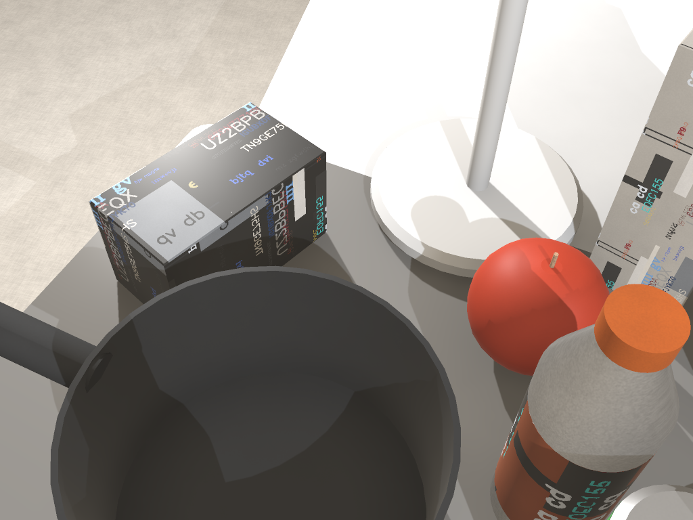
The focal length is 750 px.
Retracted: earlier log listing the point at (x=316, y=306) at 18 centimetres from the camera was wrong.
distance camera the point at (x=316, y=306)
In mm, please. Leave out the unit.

384

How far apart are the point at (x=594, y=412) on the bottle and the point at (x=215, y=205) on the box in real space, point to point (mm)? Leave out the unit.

236

